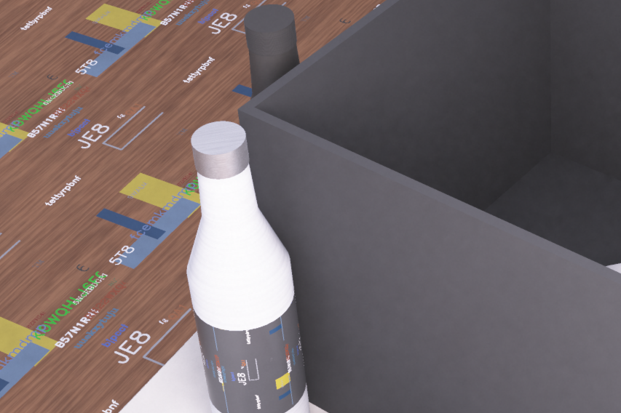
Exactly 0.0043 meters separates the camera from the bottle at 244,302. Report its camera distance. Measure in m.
That 0.0043 meters doesn't fit this picture. I'd estimate 0.998 meters.
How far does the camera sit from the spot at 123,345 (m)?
2.28 meters
